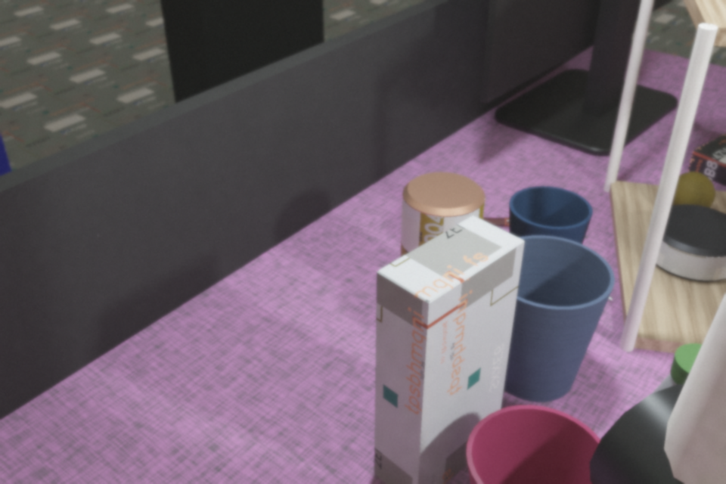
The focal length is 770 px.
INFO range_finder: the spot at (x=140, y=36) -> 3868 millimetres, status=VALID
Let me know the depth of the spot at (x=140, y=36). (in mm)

No need to estimate: it's 3868 millimetres.

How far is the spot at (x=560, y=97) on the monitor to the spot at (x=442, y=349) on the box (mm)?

Straight line: 681 millimetres.

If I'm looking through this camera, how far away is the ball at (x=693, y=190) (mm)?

That's 761 millimetres.

